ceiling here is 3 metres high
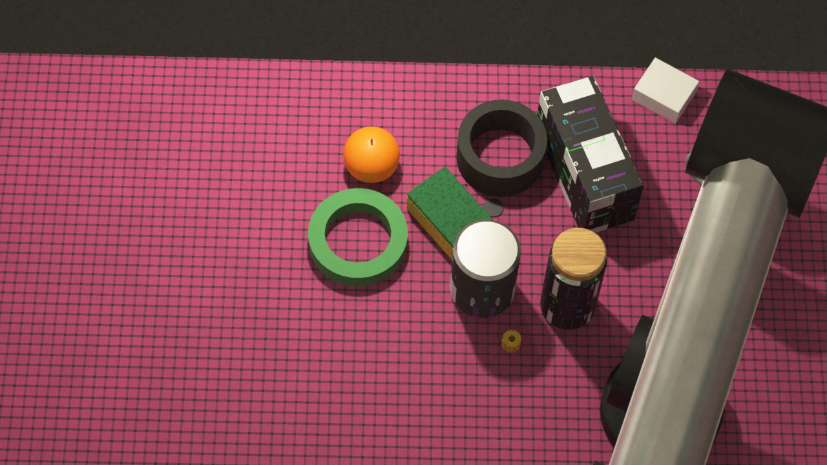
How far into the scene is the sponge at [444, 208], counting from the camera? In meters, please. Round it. 2.3 metres
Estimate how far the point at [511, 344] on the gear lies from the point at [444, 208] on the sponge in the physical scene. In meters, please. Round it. 0.2 metres
